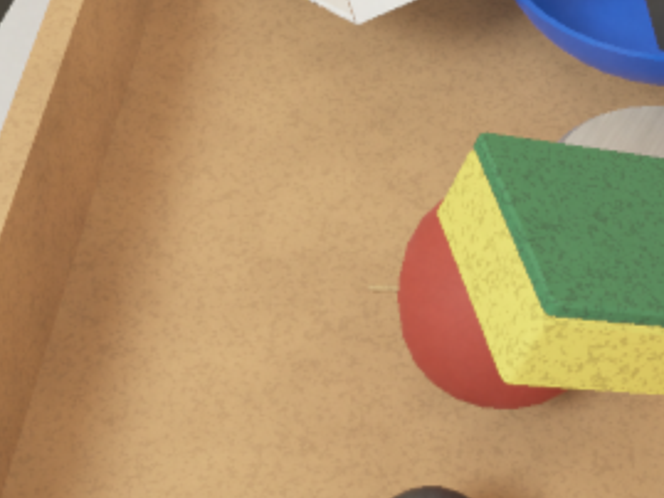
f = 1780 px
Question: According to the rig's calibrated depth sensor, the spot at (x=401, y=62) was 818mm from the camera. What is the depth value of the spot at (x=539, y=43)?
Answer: 823mm

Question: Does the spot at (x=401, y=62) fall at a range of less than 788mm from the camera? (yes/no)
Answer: no

